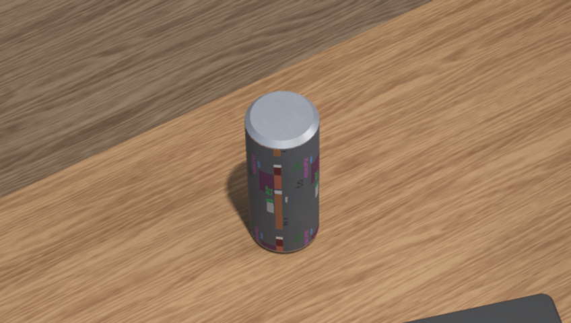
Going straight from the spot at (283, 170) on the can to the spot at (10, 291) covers 0.23 meters.
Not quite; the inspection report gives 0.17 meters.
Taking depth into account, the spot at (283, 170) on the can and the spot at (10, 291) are 0.17 meters apart.
